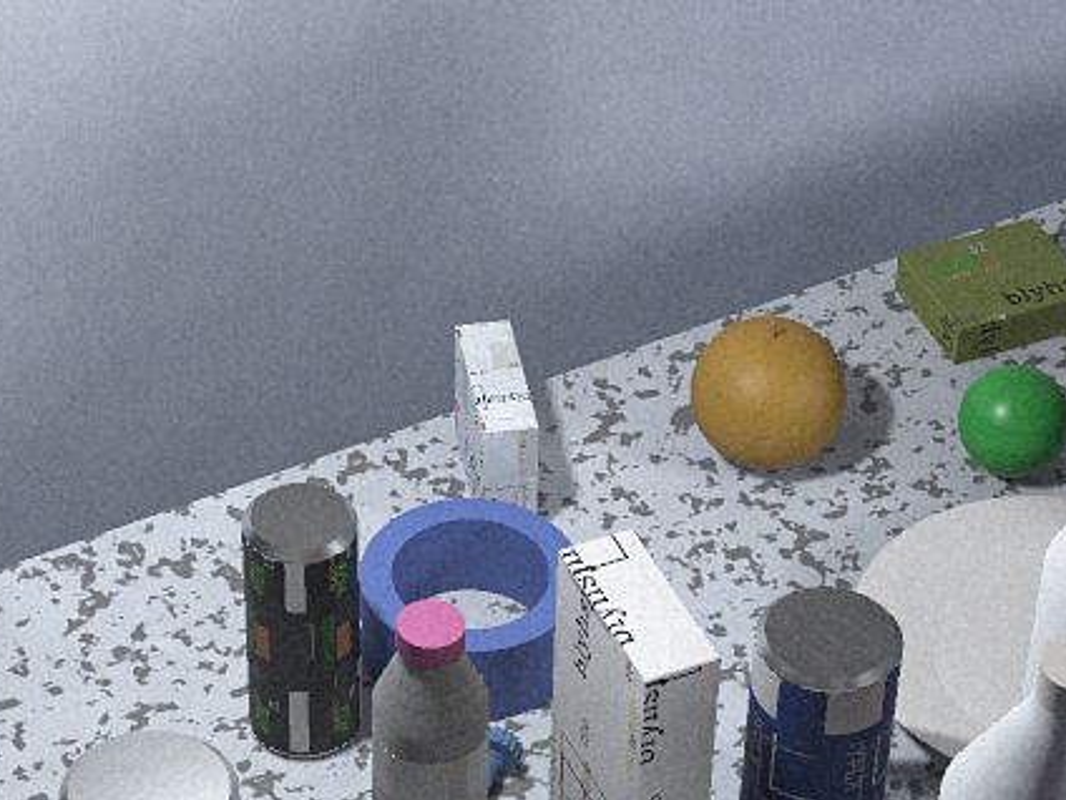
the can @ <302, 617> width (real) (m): 0.05
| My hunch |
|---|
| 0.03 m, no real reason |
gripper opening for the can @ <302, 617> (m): 0.05
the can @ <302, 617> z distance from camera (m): 1.71
